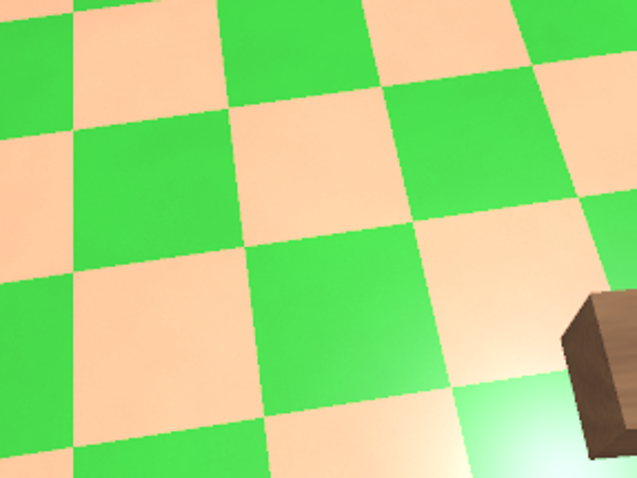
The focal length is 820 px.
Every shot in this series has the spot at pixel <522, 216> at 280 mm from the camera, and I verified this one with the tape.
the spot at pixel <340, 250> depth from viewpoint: 277 mm
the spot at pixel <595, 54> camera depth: 309 mm
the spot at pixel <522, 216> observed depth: 280 mm
